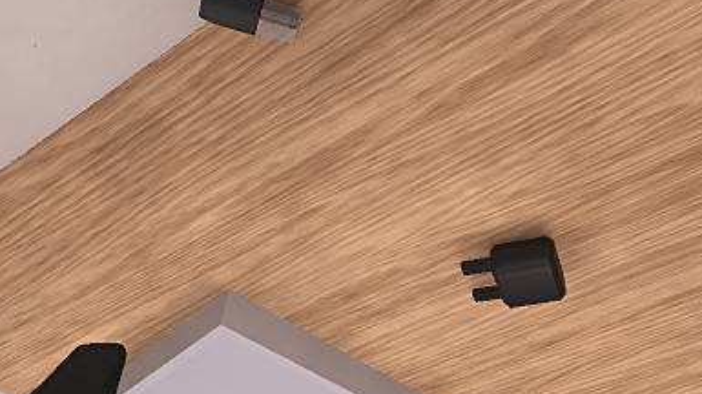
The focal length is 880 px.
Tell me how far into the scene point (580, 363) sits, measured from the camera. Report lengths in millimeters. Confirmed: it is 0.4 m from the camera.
400 millimeters
